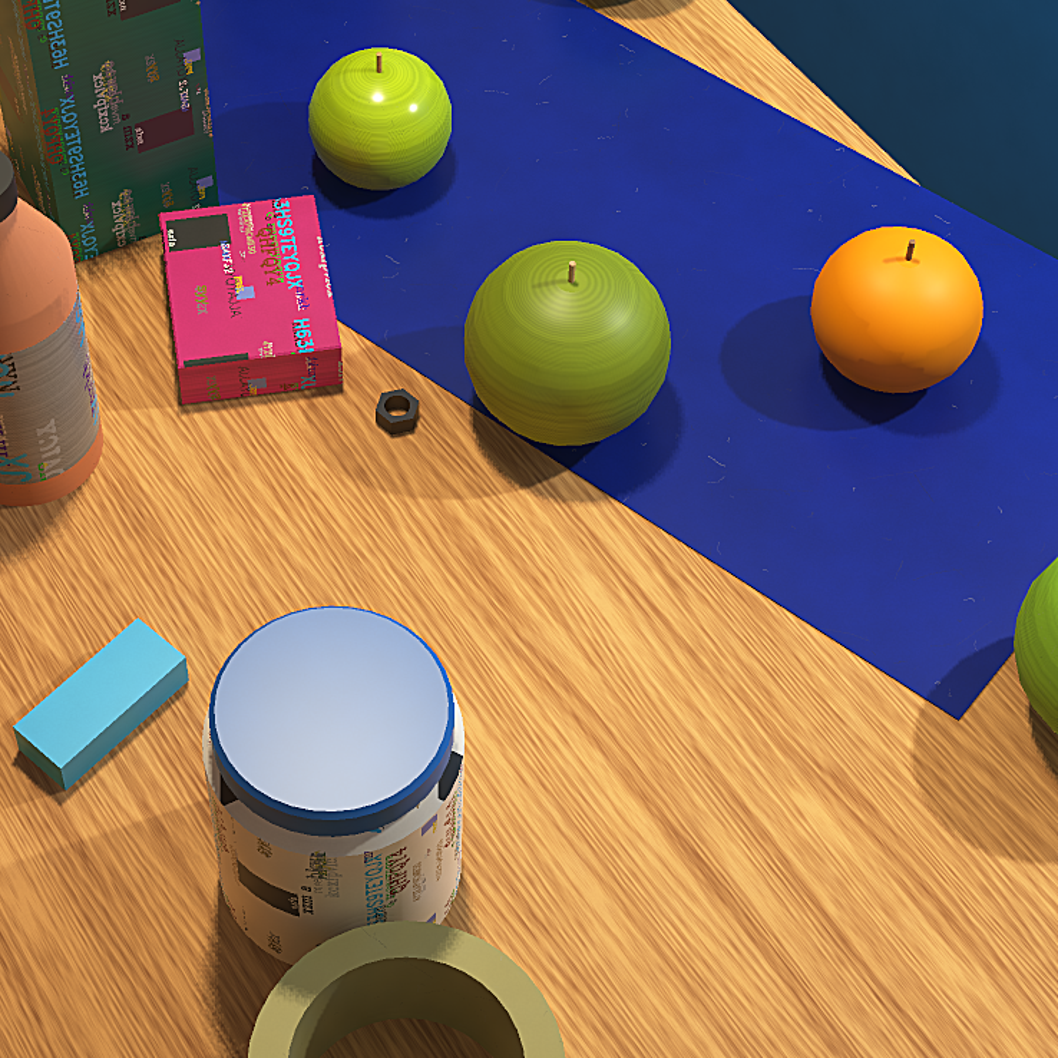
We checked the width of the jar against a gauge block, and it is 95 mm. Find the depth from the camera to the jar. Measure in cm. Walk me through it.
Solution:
Actual size = 9.5 cm (your figure)
Opposite edges: (210, 799), (464, 763)
Apparent size = √((464 − 210)² + (799 − 763)²) = 257 px
Focal length ≈ 2390 px
Distance = focal length × actual size ÷ apparent size = 2390 × 9.5 ÷ 257 = 88.3 cm
